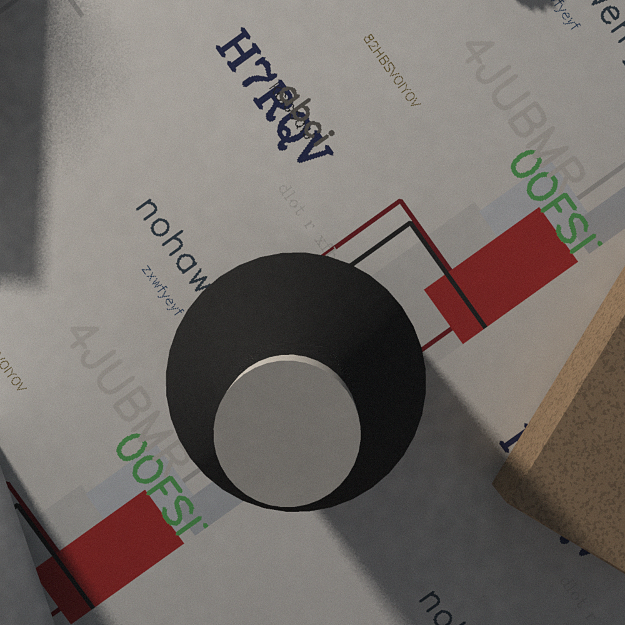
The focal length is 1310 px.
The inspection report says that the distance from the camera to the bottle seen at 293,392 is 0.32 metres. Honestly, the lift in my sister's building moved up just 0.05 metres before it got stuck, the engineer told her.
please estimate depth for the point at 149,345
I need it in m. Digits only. 0.683
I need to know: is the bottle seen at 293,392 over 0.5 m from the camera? Nope.
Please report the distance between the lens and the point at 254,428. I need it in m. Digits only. 0.32
